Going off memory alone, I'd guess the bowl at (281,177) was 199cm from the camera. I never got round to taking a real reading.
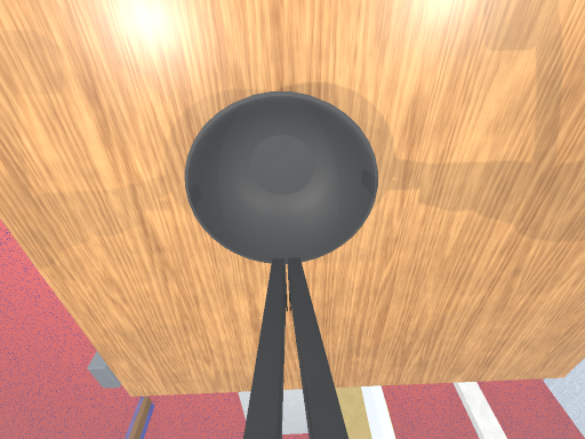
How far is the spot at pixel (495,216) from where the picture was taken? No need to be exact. 39cm
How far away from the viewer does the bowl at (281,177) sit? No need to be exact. 34cm
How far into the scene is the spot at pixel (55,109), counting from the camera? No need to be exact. 30cm
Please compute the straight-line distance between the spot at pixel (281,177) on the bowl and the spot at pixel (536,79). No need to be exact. 28cm
